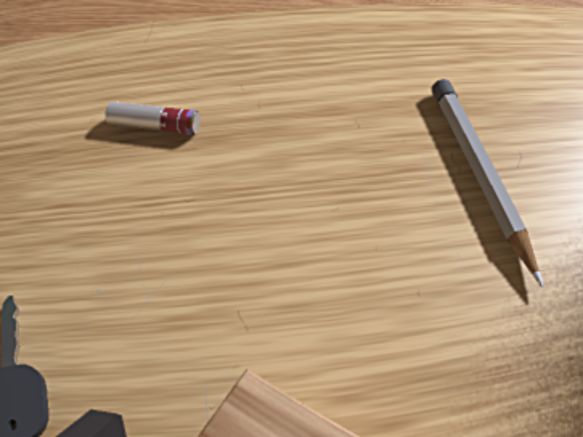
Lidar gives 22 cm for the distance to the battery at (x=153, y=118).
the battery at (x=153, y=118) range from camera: 22 cm
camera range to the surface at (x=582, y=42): 25.6 cm
